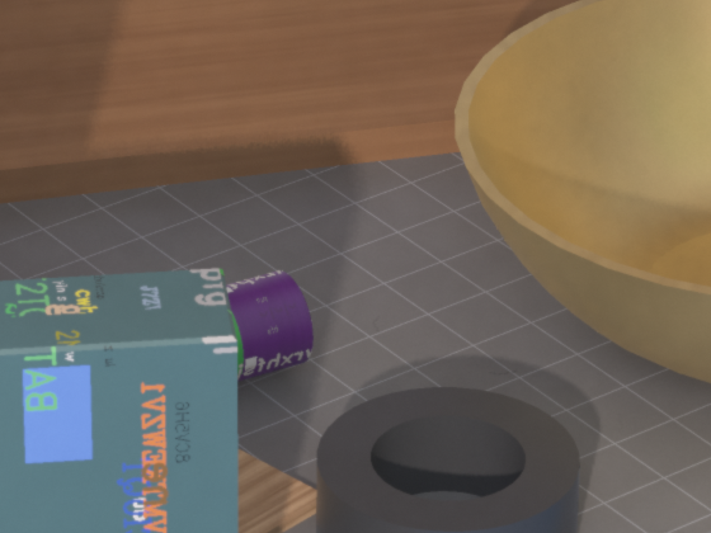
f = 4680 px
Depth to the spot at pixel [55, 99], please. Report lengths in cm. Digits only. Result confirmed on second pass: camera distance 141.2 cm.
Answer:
141.2
